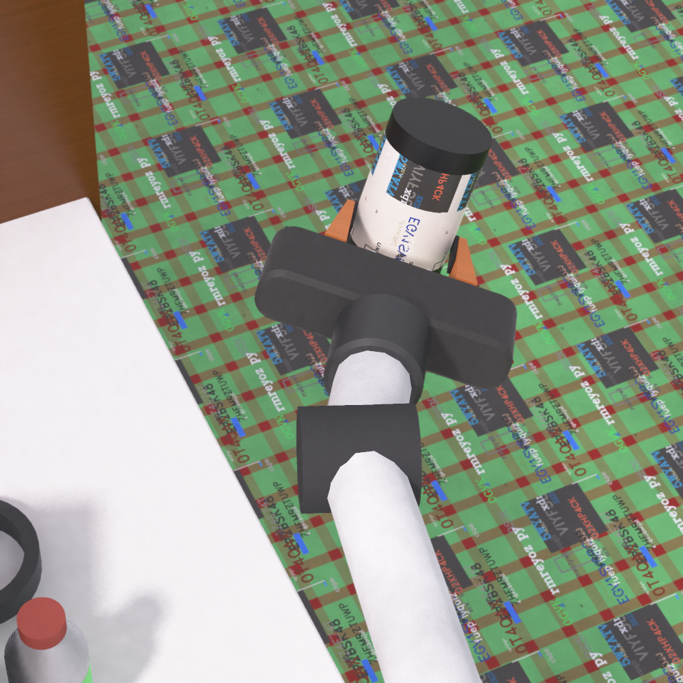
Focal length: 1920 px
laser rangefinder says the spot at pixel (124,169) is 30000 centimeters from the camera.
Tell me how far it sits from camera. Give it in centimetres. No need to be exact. Roughly 283 centimeters. The 30000 centimeters figure must have the wrong number or unit.
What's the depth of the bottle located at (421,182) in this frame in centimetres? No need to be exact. Its depth is about 115 centimeters.
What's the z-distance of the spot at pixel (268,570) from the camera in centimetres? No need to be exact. I'd say 138 centimeters.
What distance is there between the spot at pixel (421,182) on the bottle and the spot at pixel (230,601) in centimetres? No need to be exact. About 38 centimeters apart.
